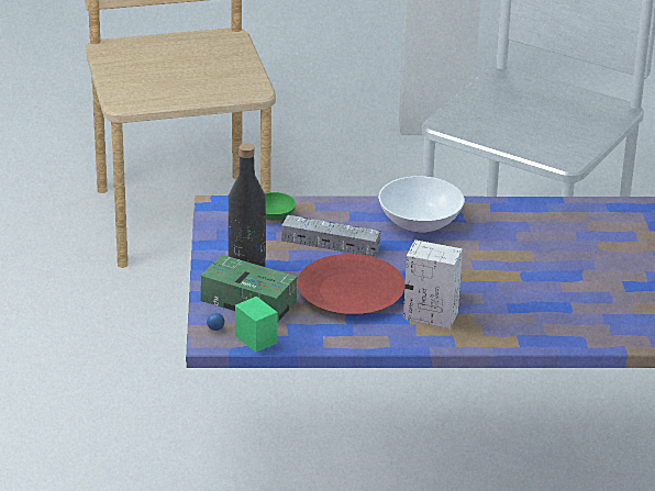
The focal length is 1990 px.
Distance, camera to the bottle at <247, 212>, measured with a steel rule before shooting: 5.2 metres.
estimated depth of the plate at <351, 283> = 5.33 metres
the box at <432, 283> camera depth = 5.11 metres
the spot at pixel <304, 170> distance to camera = 7.38 metres
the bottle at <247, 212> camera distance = 5.2 metres
